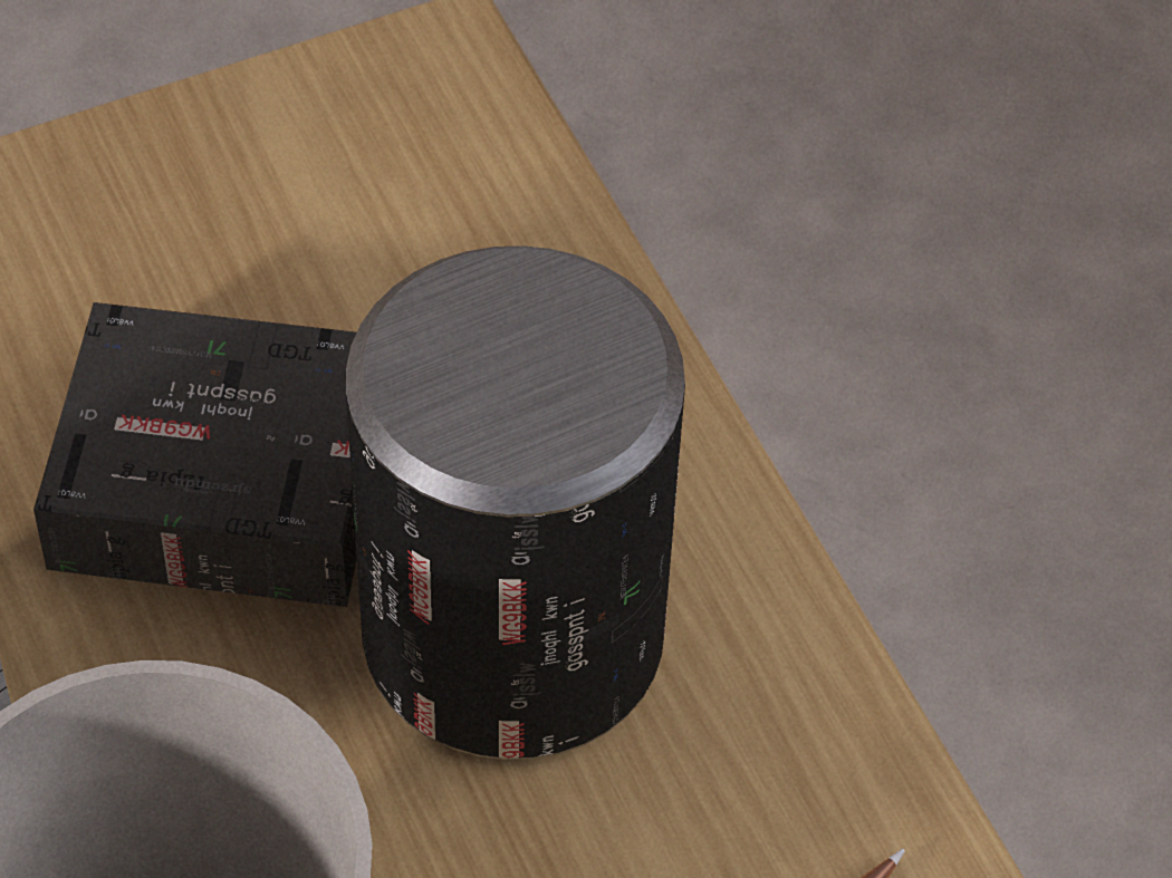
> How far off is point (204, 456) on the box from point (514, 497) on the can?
approximately 5 inches
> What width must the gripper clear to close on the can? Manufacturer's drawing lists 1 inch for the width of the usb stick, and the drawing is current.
approximately 3 inches
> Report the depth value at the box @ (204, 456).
approximately 29 inches
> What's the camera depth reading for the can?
approximately 25 inches
